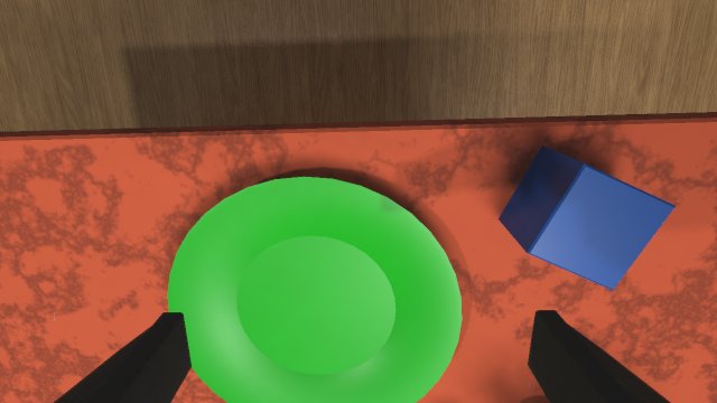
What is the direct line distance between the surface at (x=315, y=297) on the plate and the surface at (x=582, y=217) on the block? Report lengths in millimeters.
149 millimeters
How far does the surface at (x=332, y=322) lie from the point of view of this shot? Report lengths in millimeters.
243 millimeters
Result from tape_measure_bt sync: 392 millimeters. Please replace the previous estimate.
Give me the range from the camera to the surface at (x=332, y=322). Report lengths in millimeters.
392 millimeters
